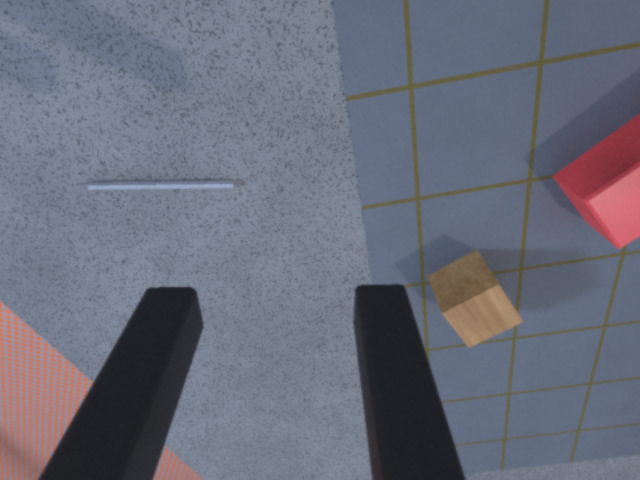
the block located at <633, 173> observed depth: 16.6 cm
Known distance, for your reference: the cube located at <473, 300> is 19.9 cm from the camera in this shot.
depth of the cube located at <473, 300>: 19.9 cm
